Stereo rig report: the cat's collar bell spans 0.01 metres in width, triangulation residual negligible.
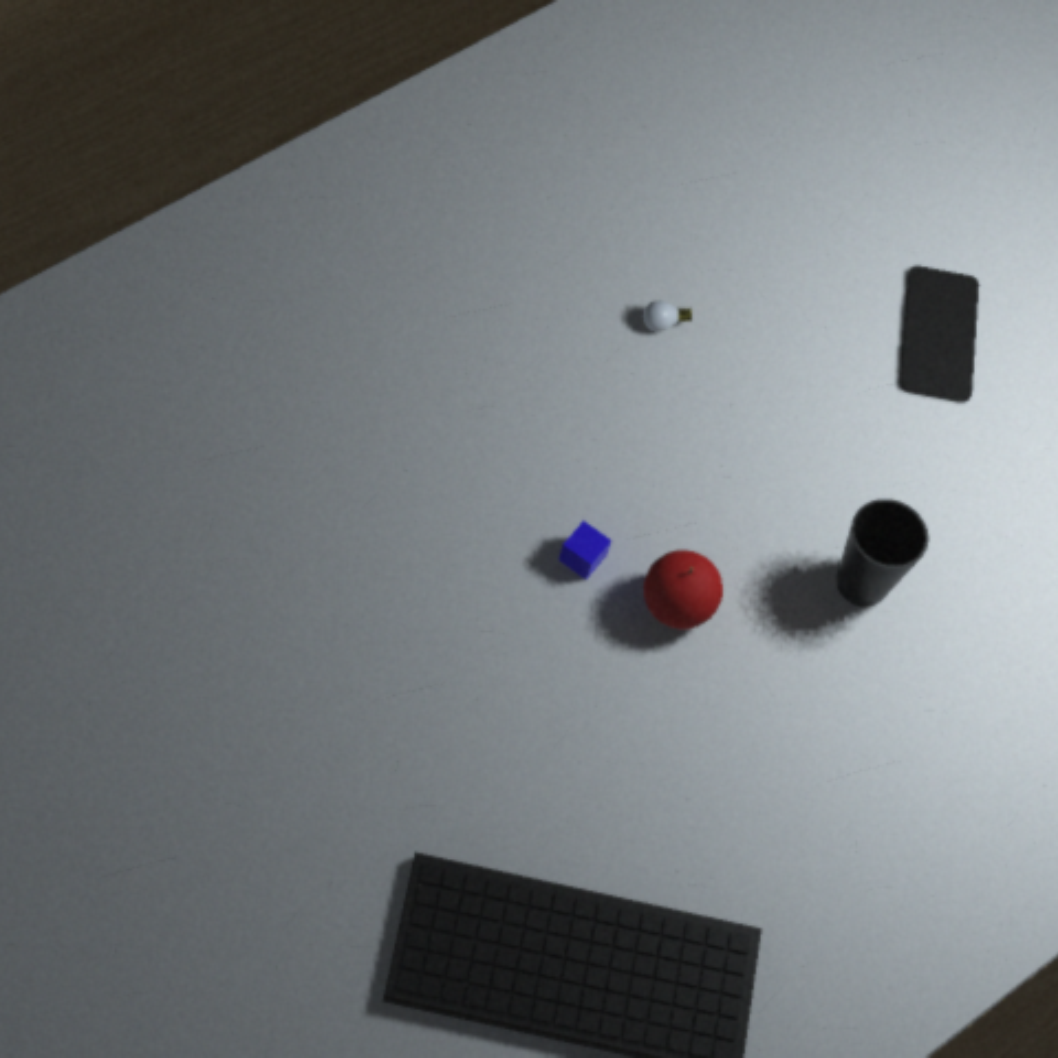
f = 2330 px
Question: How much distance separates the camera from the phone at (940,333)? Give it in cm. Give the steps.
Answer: Actual size ≈ 7.0 cm
Endpoints: (905, 331), (975, 337)
Size in the image = sqrt((975 - 905)^2 + (337 - 331)^2) = 70 px
Depth = focal length * actual size / size in the image = 2330 * 7.0 / 70 = 233.0 cm
